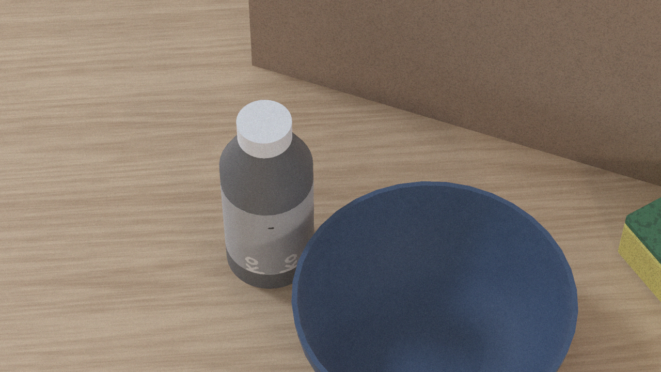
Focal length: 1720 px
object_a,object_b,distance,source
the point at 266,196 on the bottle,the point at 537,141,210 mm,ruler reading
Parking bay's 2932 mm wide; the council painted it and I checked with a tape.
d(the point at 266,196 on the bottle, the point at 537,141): 210 mm
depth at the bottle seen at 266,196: 940 mm
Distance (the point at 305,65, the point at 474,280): 190 mm
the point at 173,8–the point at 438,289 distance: 282 mm
